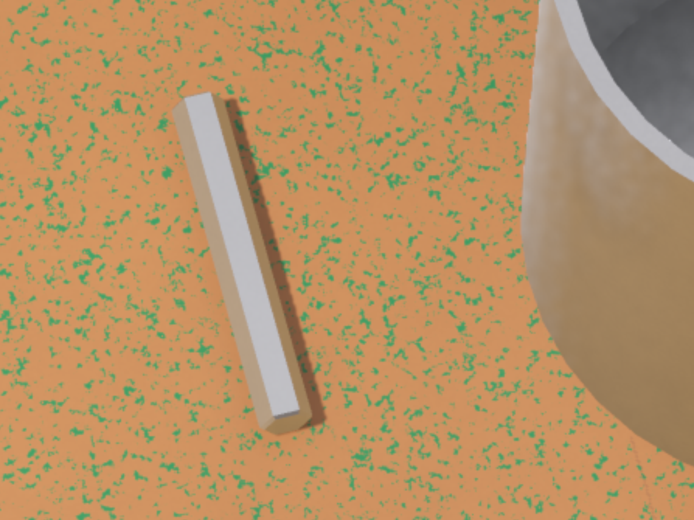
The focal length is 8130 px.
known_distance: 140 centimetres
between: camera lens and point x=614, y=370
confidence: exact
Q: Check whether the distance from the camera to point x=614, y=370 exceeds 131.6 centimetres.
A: Yes
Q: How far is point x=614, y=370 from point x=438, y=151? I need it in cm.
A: 6.1 centimetres
